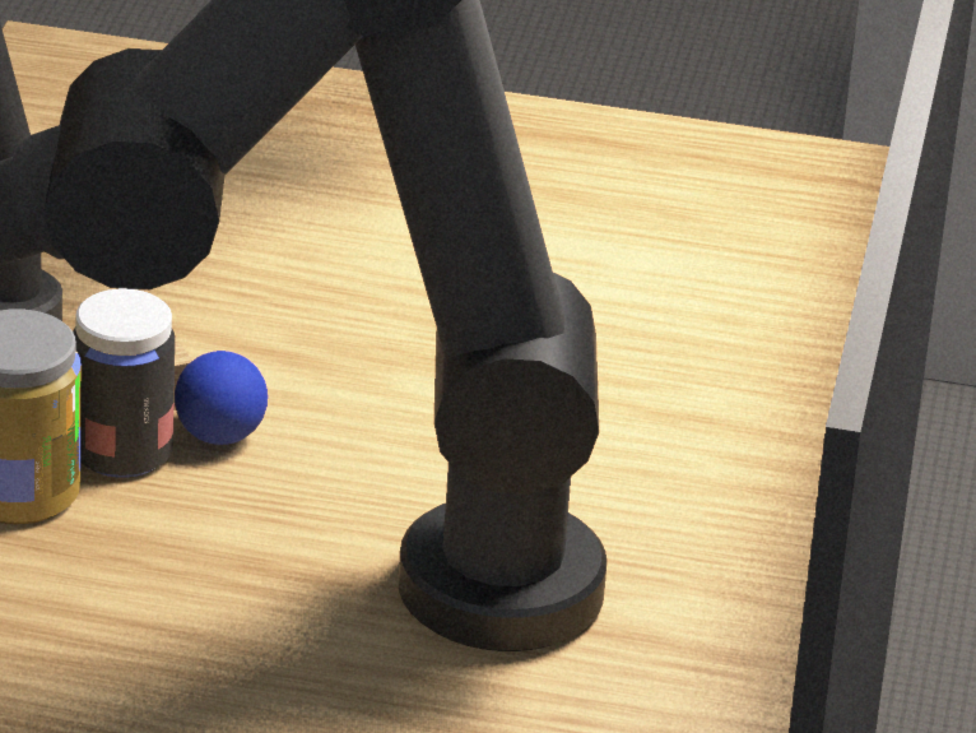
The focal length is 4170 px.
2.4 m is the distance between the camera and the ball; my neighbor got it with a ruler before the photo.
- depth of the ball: 2.4 m
